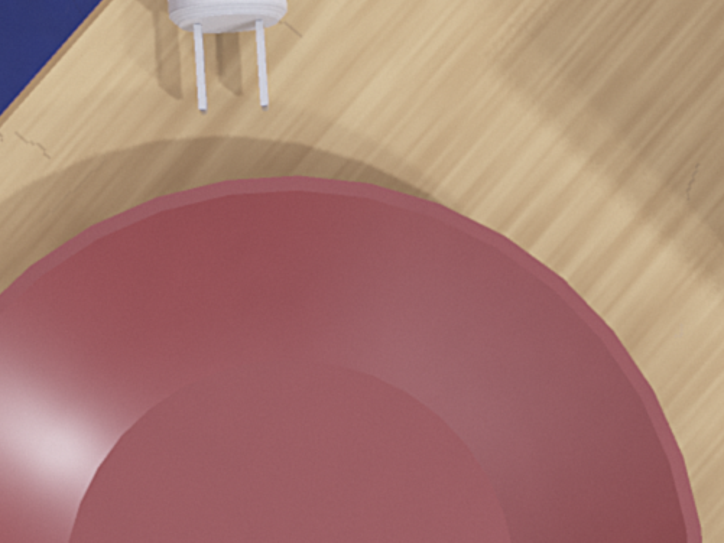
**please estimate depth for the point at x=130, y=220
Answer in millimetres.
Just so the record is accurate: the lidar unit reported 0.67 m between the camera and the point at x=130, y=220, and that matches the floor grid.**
670 millimetres.

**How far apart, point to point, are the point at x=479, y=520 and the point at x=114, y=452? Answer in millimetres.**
About 105 millimetres.

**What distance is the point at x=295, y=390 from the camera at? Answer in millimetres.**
About 695 millimetres.

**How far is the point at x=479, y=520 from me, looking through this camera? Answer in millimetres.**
About 694 millimetres.

